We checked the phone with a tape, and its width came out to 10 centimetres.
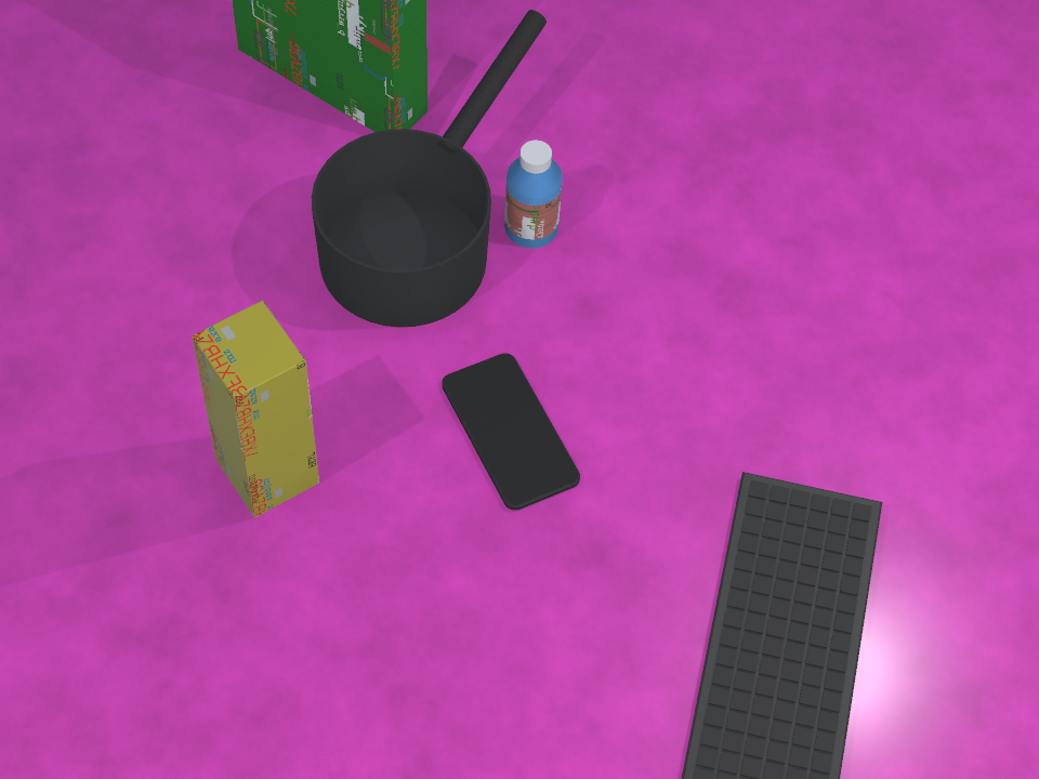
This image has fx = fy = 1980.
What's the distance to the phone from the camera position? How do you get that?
Physical size ~ 10.0 cm, as given
Edge pixels: (475, 449), (544, 412)
Size in pixels = sqrt((544 - 475)**2 + (449 - 412)**2) = 78 px
Depth = focal length * physical size / size in pixels = 1980 * 10.0 / 78 = 253.8 cm
